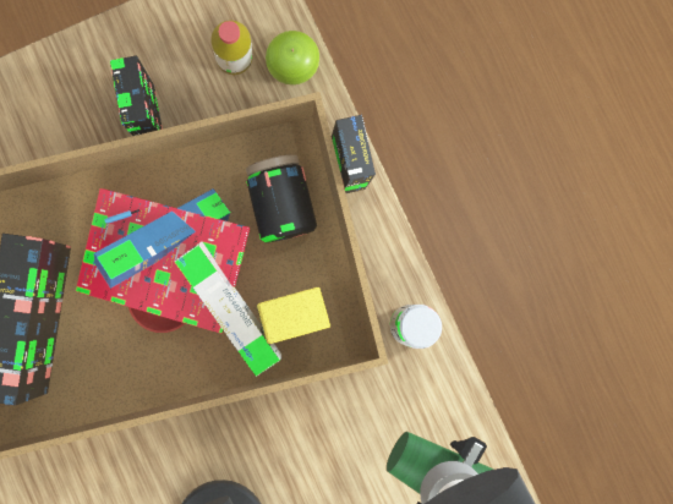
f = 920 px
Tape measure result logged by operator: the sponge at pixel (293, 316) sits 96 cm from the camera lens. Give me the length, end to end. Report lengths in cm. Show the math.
Depth ≈ 96.0 cm (as stated)
Edges: (262, 324), (324, 307)
Apparent span = √((324 − 262)² + (324 − 307)²) = 64 px
True span = depth × apparent span ÷ focal length = 96.0 × 64 ÷ 920 = 6.7 cm
